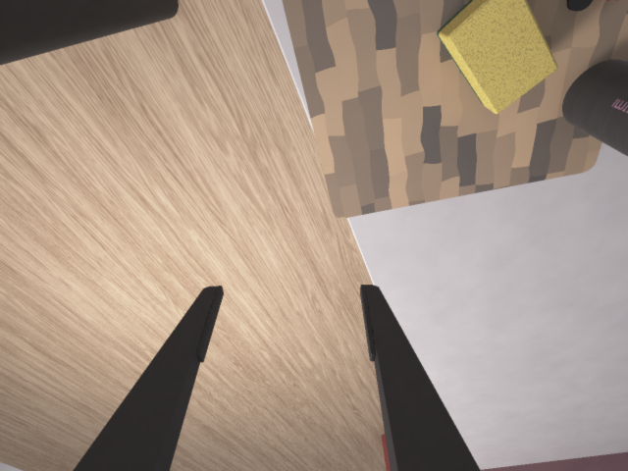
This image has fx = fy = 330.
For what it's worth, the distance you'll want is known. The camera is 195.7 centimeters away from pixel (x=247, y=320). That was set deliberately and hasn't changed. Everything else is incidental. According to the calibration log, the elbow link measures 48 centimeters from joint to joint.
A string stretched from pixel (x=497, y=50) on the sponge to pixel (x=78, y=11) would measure 69.2 centimeters.
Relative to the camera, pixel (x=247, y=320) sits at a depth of 195.7 centimeters.
